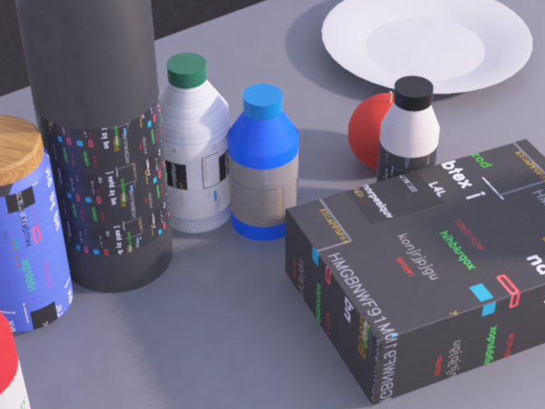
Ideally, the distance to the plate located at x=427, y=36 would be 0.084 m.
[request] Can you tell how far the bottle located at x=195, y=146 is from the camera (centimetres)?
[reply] around 81.6 centimeters
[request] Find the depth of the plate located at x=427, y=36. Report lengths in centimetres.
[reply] around 109.6 centimeters
